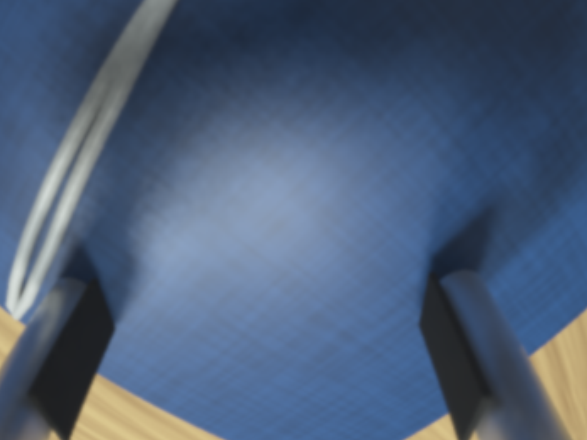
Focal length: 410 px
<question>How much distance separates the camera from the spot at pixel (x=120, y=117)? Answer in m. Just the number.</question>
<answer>0.061</answer>
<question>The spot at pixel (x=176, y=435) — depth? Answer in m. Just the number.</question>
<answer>0.105</answer>
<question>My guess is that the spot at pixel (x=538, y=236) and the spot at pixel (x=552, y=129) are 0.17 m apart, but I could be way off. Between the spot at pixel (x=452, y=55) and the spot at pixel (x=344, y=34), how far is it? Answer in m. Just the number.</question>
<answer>0.018</answer>
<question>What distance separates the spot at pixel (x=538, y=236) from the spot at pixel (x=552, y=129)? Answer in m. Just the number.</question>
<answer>0.023</answer>
